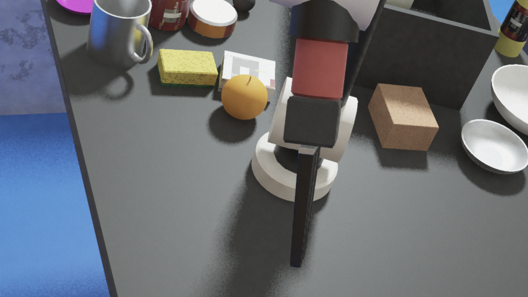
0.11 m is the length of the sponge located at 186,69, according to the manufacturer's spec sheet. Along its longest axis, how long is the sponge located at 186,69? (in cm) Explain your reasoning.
Actual size ≈ 11.0 cm (from the question)
So the length is 11.0 cm.
